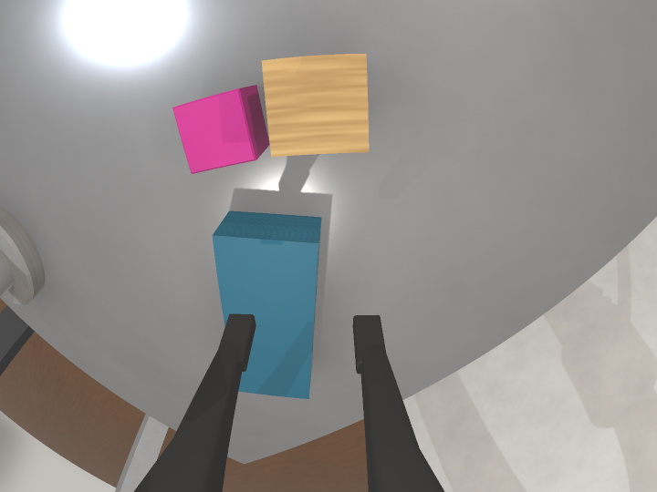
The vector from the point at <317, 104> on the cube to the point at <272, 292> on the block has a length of 97 mm.
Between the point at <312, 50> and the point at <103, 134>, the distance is 127 mm.
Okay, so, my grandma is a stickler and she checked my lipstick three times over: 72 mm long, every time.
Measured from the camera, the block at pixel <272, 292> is 169 mm away.
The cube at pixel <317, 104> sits 114 mm from the camera.
